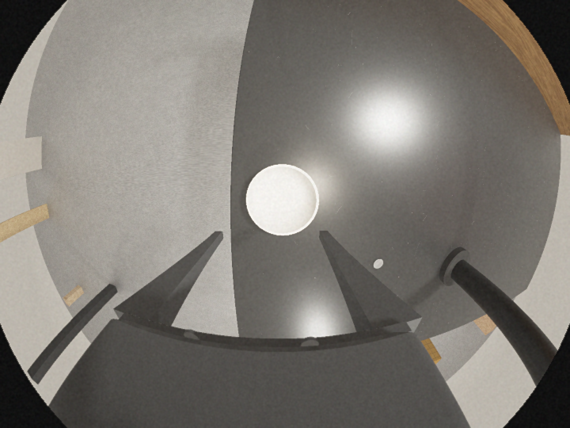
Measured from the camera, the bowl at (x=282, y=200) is 25.5 cm away.
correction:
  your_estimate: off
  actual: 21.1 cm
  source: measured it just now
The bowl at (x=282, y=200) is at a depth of 21.1 cm.
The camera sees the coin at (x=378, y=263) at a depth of 23.6 cm.
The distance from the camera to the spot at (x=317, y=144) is 19.6 cm.
